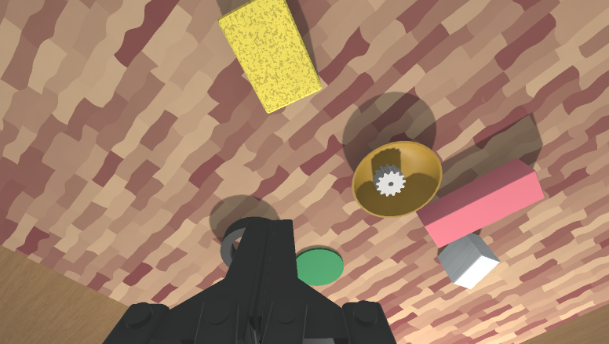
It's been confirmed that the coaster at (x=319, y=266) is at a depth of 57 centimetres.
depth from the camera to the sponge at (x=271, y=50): 34 centimetres
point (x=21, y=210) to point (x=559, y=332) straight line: 344.7 centimetres
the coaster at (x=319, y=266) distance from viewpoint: 57 centimetres
